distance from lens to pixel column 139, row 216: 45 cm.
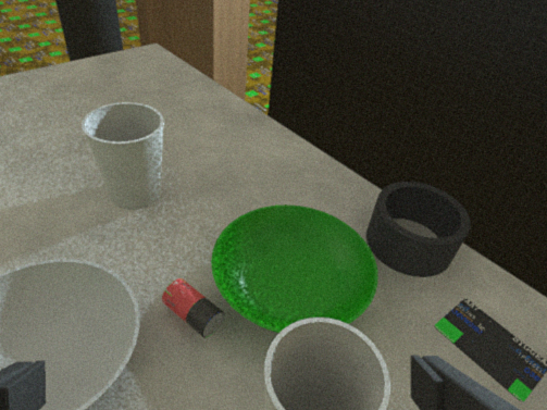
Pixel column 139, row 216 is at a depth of 45 cm.
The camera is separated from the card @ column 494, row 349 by 36.7 cm.
